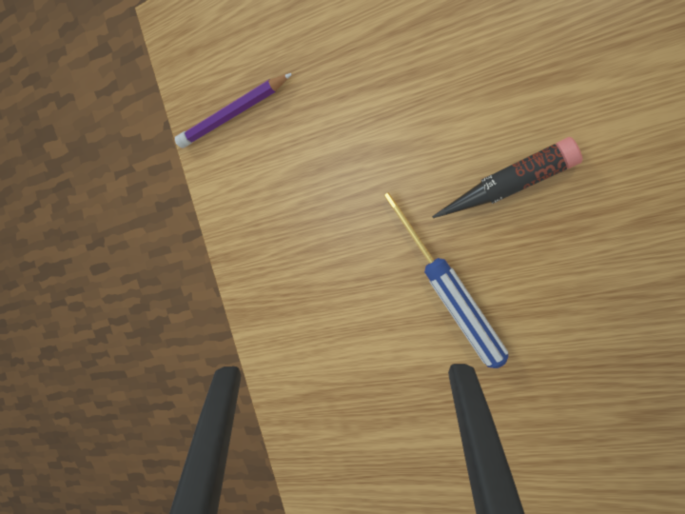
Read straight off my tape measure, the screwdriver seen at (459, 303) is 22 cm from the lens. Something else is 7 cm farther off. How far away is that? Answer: 29 cm
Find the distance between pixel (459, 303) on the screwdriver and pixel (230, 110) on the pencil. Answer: 17 cm
